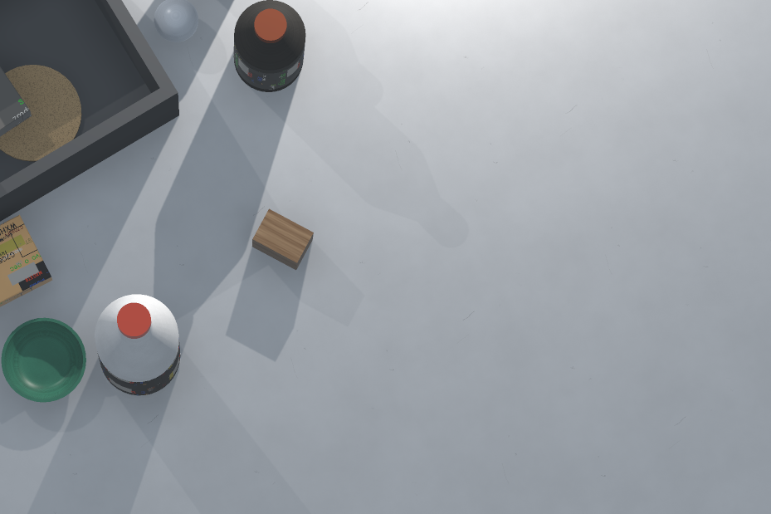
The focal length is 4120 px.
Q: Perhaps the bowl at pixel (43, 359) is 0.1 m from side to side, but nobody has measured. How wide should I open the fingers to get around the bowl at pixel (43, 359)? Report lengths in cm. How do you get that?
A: Distance ≈ 389.5 cm
Endpoints: (13, 390), (73, 330)
Size in the image = √((73 - 13)² + (390 - 330)²) = 85 px
True size = distance × size in the image / focal length = 389.5 × 85 / 4120 = 8.0 cm
